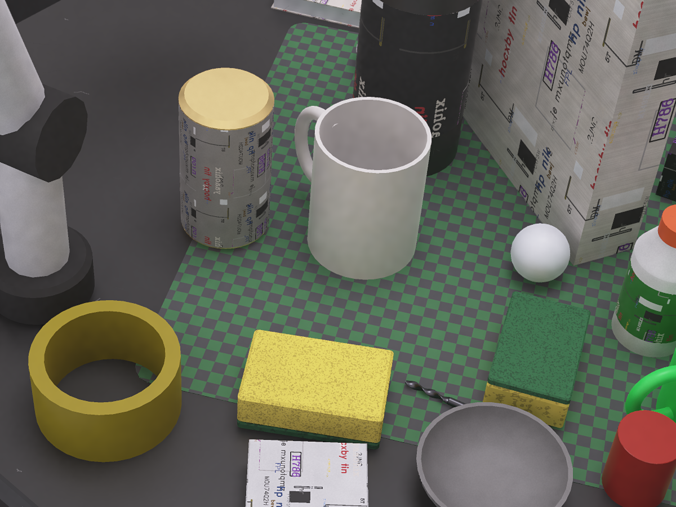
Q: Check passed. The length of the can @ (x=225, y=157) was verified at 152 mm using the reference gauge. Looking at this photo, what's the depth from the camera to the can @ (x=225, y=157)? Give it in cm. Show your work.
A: Real size = 15.2 cm (as stated)
Opposite edges: (226, 67), (226, 248)
Size in pixels = 248 - 67 = 181 px
Focal length: about 1390 px
Depth = focal length * real size / size in pixels = 1390 * 15.2 / 181 = 116.7 cm
